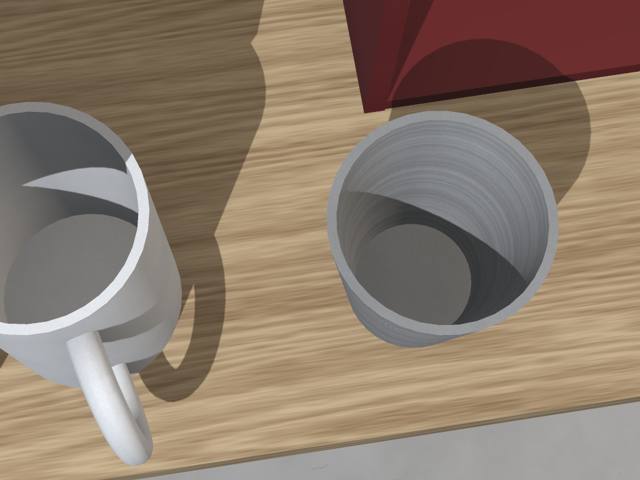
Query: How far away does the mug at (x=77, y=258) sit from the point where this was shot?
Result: Close to 430 mm.
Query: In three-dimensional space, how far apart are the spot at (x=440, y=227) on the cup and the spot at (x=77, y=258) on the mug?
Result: Around 135 mm, point to point.
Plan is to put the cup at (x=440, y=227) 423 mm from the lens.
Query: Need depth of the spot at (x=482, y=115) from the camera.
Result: The spot at (x=482, y=115) sits about 454 mm away.
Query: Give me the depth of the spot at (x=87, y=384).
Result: Roughly 328 mm from the viewpoint.
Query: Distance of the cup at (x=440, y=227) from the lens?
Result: 435 mm, roughly.
